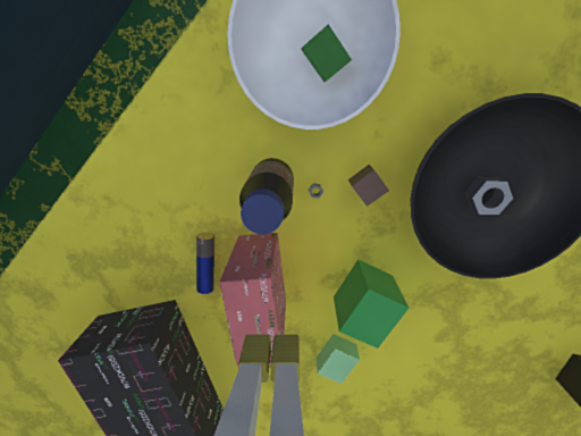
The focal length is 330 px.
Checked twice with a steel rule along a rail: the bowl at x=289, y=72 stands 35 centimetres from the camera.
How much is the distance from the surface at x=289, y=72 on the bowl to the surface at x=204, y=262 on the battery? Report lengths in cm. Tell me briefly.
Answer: 24.8 centimetres
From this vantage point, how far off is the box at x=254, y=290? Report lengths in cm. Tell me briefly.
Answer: 32.3 centimetres from the camera.
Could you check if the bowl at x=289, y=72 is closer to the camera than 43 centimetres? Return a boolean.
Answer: true
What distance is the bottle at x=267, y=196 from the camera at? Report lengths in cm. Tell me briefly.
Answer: That's 27.7 centimetres.
